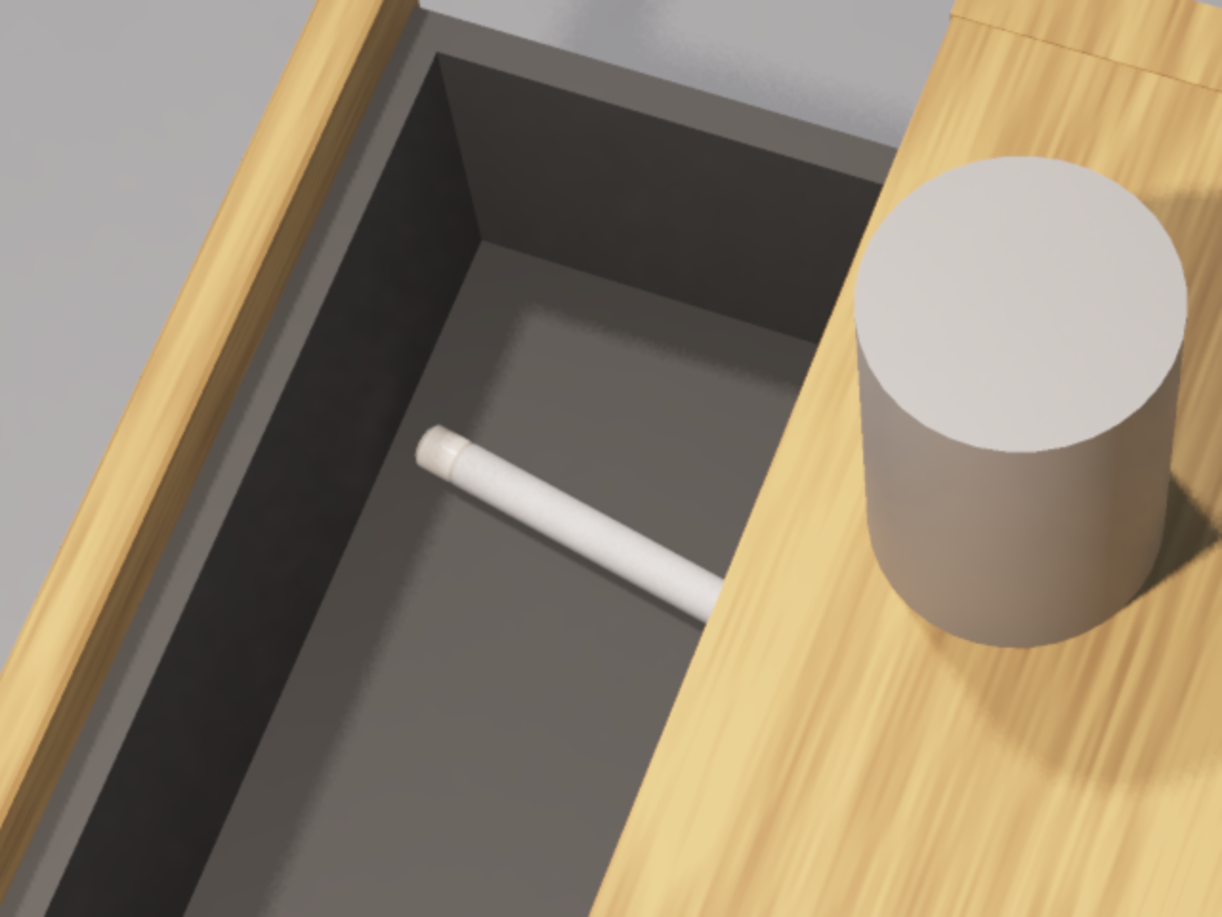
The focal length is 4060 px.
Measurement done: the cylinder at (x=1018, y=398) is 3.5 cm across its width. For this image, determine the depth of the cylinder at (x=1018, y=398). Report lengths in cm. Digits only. 44.3
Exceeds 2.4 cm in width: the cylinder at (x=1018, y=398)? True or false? true
